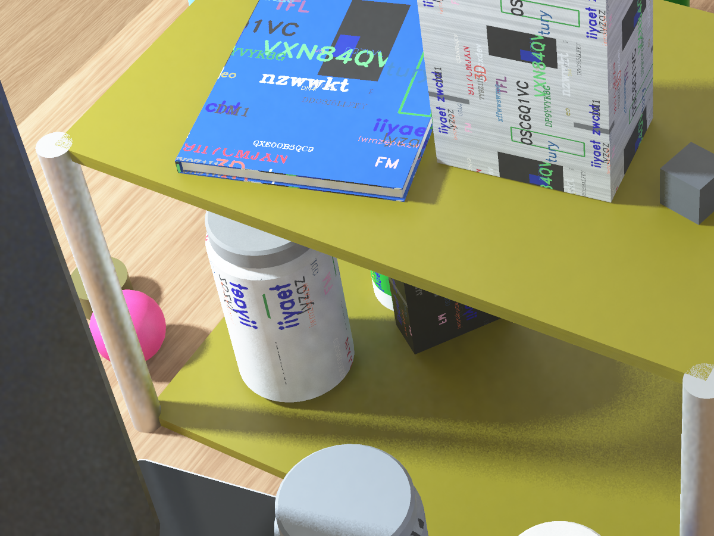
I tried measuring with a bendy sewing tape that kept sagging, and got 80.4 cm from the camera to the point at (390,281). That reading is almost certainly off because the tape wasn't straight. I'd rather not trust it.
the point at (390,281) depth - 111.5 cm
